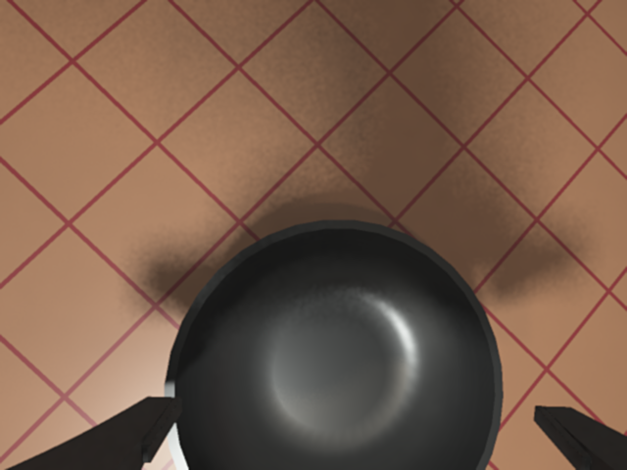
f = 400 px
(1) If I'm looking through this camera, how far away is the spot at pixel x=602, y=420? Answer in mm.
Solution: 167
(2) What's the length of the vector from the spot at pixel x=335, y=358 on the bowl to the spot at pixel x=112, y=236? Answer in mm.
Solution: 95
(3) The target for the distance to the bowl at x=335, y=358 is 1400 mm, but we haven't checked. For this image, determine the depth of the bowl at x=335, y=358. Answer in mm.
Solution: 151
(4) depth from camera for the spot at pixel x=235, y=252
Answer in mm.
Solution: 154
